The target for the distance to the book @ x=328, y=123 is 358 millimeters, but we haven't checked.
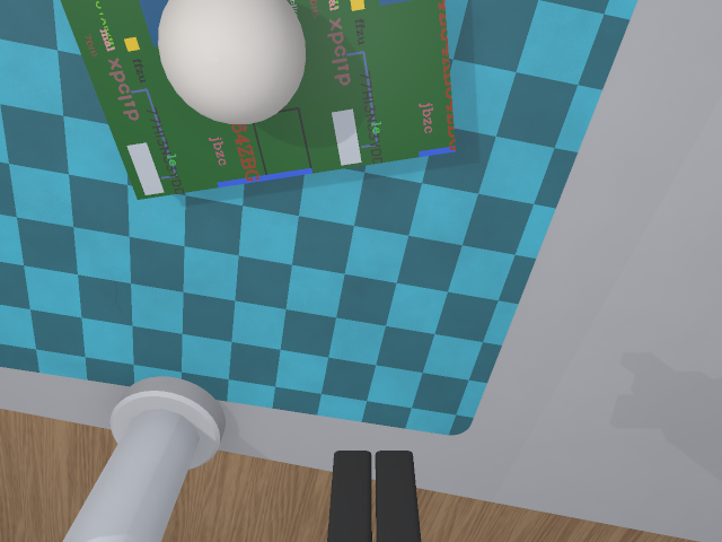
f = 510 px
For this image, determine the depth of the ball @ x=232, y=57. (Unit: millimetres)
roughly 209 millimeters

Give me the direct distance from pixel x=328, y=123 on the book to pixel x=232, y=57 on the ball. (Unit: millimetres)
roughly 84 millimeters

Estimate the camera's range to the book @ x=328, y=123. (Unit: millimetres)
roughly 286 millimeters

